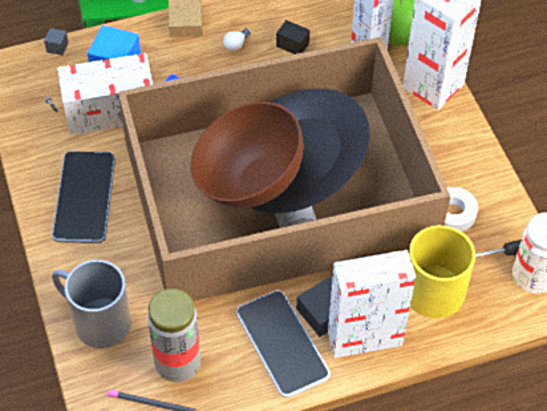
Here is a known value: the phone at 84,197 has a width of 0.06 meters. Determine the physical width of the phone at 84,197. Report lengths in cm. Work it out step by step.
Real size ≈ 6.0 cm (from the question)
There's nothing to calculate: the width is 6.0 cm.
